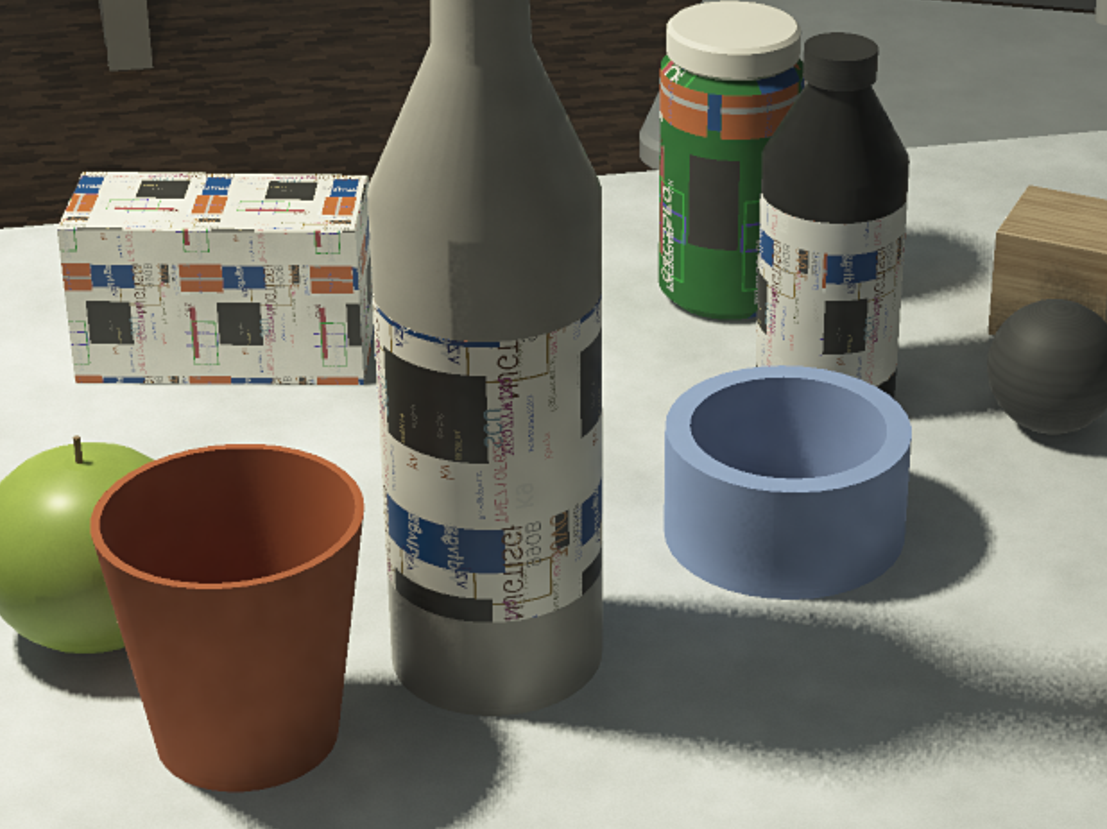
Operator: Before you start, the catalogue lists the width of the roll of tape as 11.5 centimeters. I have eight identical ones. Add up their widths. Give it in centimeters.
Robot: Going by the figure you gave, it's 92 centimeters.
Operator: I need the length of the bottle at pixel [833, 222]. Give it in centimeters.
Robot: The true length of the bottle at pixel [833, 222], not its pixel size, is 17.5 centimeters.
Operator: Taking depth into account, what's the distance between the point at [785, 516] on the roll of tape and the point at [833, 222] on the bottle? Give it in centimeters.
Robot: The direct distance between the point at [785, 516] on the roll of tape and the point at [833, 222] on the bottle works out to 17.9 centimeters.
